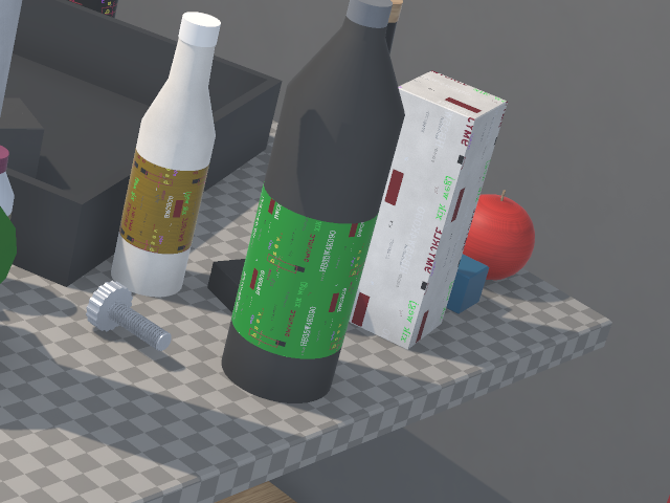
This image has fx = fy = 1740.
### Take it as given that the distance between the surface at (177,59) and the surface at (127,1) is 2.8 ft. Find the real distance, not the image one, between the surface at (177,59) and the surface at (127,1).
According to the information above, 2.8 ft.

